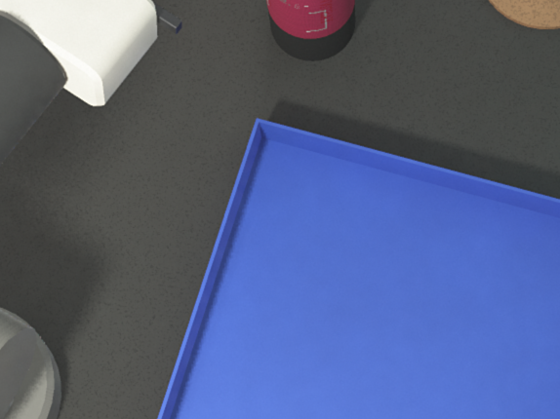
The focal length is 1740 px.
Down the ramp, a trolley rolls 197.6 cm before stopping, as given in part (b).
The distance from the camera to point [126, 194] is 118.8 cm.
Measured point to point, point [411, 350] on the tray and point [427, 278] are 5 cm apart.
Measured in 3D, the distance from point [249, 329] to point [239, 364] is 2.4 cm.
